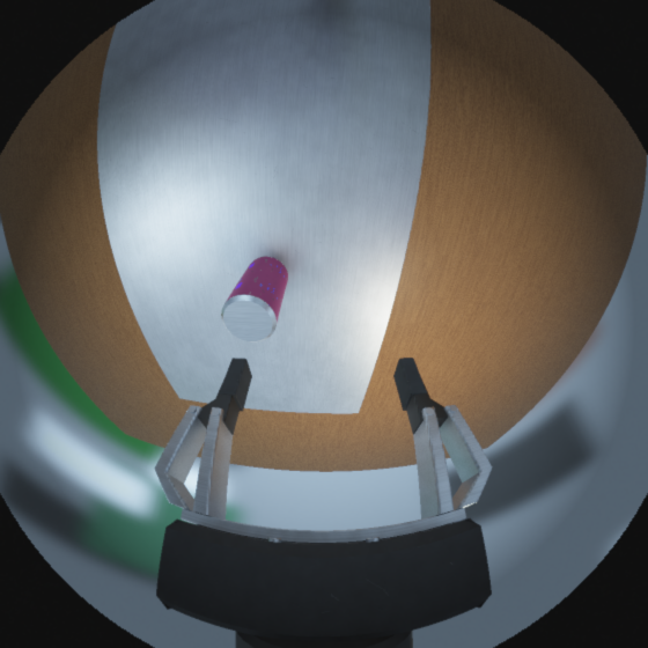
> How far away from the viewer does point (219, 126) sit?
7.8 inches
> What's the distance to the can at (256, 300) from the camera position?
9.1 inches
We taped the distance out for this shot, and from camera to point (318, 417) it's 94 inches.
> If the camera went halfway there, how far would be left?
47 inches
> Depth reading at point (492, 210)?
41.1 inches
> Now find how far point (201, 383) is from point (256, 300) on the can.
16.4 inches
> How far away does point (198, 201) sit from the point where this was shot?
10.3 inches
